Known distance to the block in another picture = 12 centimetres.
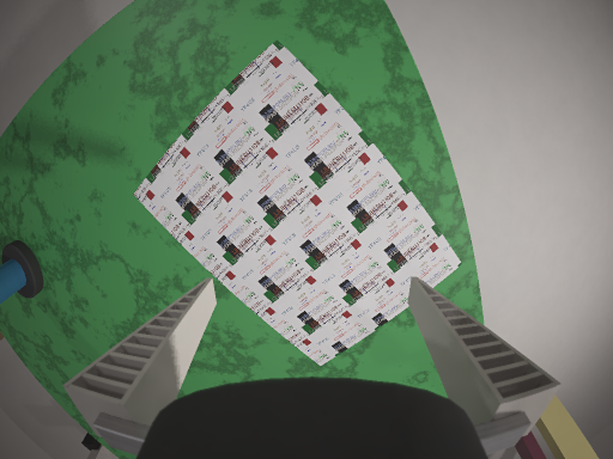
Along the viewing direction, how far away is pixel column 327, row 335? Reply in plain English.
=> About 33 centimetres from the camera.
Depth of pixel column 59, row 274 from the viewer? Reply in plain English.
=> I'd estimate 31 centimetres.
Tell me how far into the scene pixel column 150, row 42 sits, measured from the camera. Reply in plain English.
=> Roughly 23 centimetres from the viewpoint.
